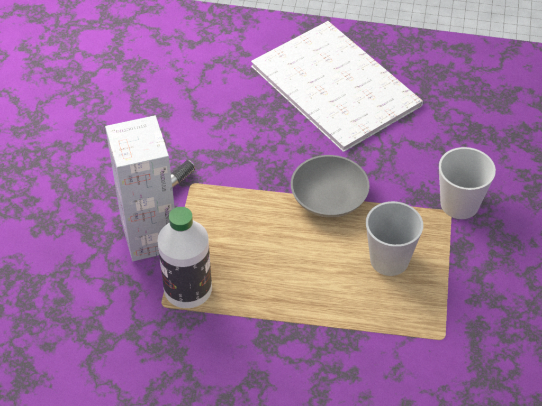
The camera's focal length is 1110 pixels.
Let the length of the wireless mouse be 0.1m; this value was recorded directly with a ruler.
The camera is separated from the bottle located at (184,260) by 1.43m.
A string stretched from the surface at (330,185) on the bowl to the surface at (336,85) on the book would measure 0.2m.
